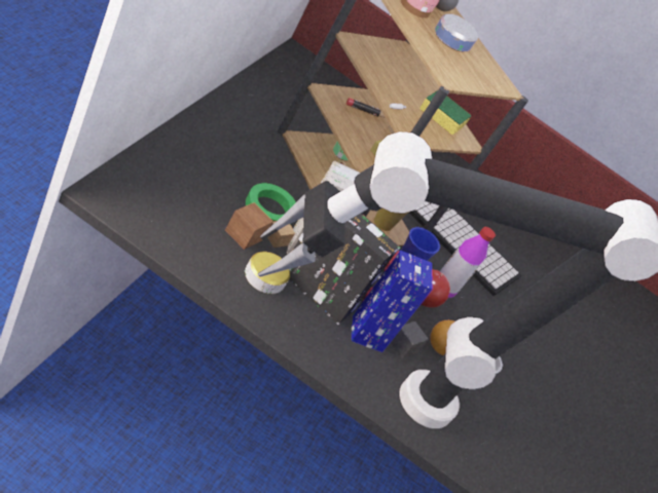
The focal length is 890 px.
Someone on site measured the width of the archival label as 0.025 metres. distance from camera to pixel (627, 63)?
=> 3.8 metres.
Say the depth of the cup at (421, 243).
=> 2 metres.
